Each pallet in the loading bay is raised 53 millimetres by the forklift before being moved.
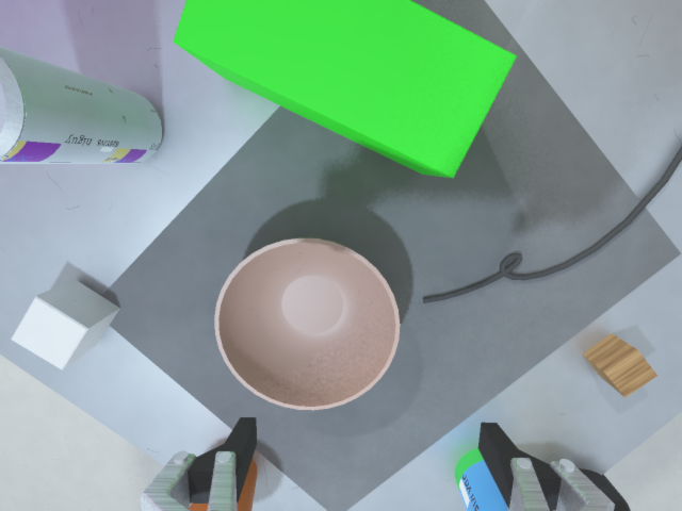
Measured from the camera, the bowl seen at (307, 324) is 318 millimetres away.
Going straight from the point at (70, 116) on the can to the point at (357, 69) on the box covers 146 millimetres.
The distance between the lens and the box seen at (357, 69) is 194 millimetres.
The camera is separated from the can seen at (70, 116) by 189 millimetres.
